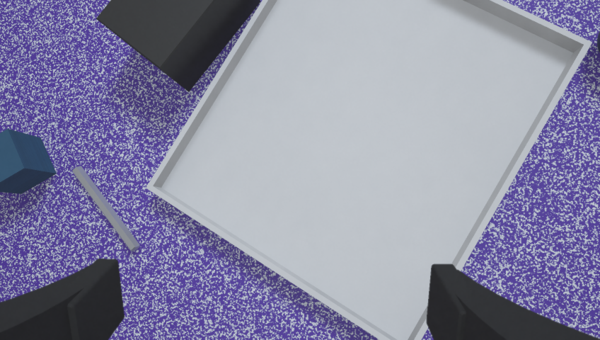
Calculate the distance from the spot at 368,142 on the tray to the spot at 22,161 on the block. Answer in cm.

24.4

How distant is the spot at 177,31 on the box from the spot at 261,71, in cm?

6.6

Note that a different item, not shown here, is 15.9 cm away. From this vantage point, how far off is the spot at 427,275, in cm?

27.8

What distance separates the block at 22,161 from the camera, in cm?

29.3

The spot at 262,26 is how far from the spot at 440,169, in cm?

16.8

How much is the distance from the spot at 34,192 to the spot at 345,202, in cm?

24.1

